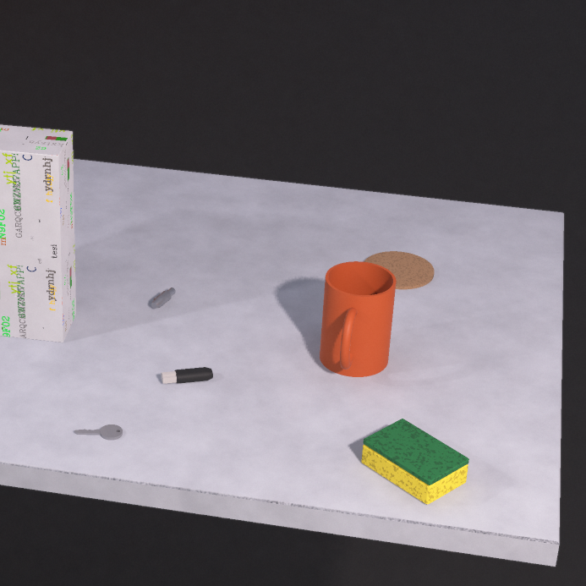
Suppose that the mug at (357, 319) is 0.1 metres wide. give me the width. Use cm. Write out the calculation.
Physical size: about 10.0 cm (from the question)
Answer: 10.0 cm
